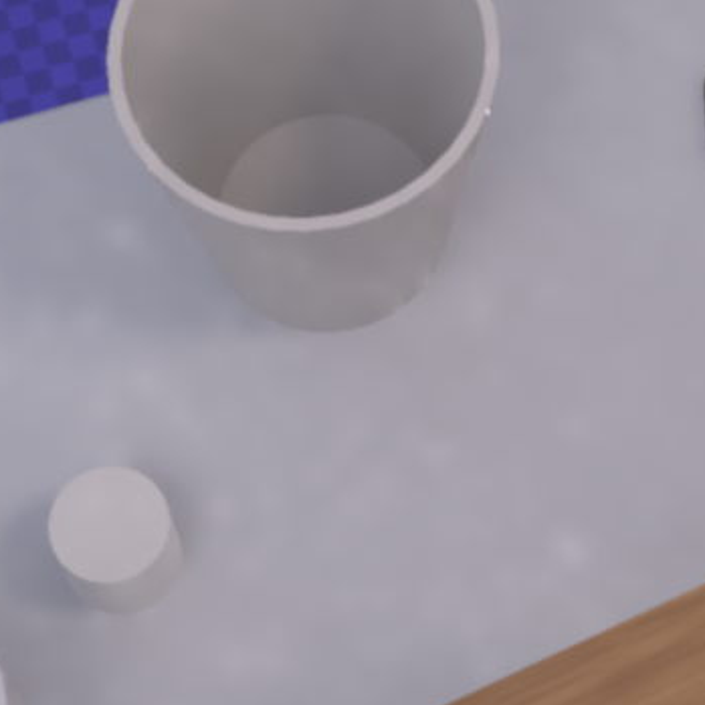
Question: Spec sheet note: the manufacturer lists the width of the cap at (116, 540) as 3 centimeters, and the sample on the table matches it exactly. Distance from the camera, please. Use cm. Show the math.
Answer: Real span = 3.0 cm (as stated)
Opposite edges: (63, 566), (168, 514)
Span in the image = √((168 - 63)² + (566 - 514)²) = 117 px
Focal length ≈ 2810 px
Distance = focal length × real span / span in the image = 2810 × 3.0 / 117 = 72.1 cm
